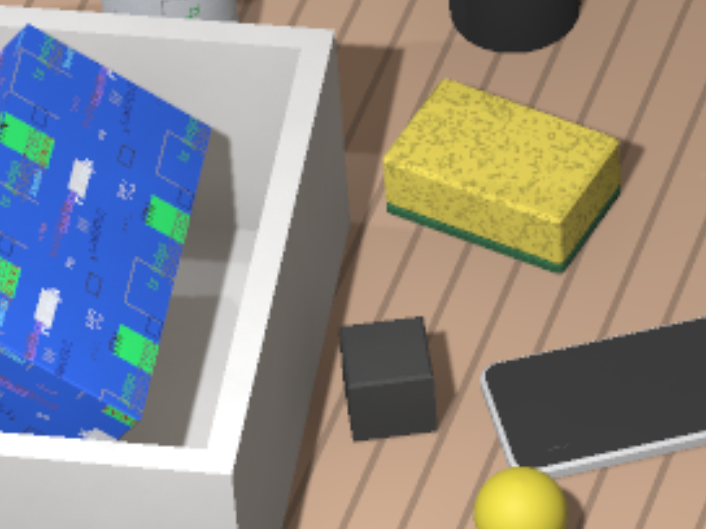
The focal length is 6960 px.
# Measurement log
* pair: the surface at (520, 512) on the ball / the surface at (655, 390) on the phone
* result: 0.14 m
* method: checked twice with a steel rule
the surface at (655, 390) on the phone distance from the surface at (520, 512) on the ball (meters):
0.14
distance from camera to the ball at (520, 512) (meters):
3.66
